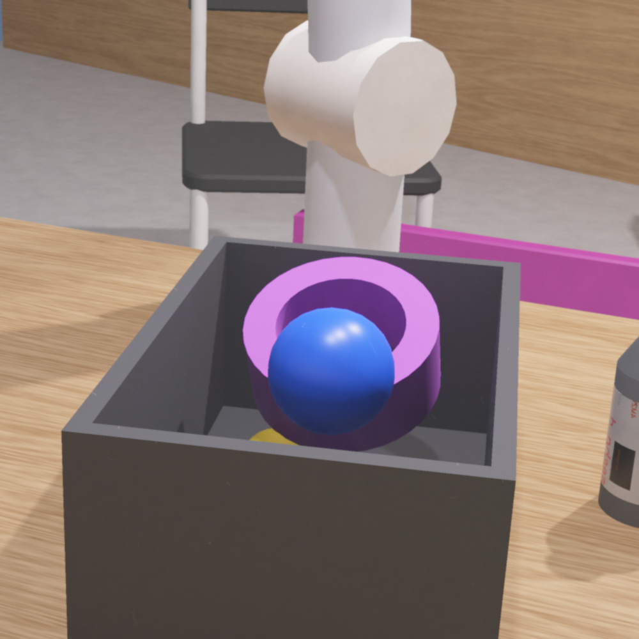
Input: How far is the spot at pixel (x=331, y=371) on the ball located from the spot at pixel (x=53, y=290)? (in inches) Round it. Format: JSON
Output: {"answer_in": 20}
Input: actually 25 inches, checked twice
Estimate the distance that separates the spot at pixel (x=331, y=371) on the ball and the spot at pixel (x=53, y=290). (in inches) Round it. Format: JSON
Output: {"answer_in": 25}
